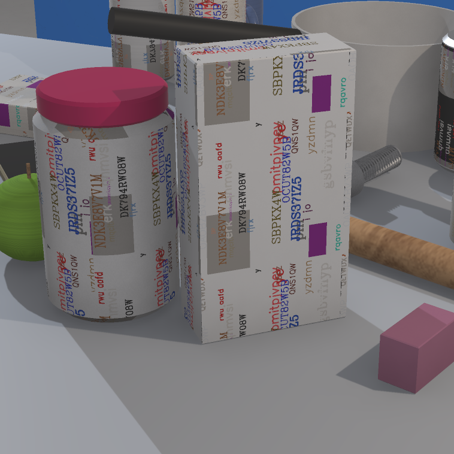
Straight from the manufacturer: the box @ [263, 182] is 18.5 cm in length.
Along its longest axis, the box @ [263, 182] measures 18.5 cm.
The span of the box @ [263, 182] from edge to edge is 10.7 cm.
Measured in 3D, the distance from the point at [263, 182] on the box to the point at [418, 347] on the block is 13.5 cm.
